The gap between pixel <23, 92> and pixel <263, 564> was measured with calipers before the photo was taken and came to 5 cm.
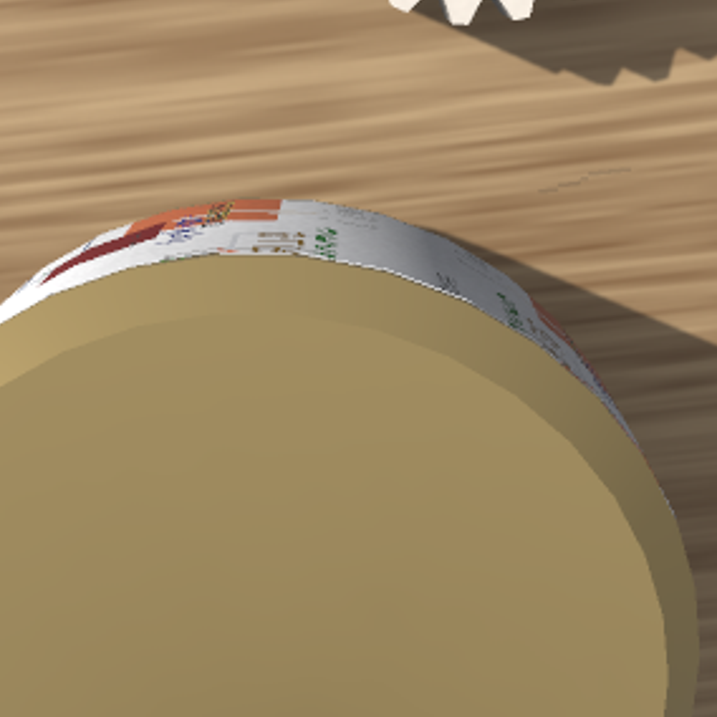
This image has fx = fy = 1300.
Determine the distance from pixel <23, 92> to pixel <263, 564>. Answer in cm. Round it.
5 cm
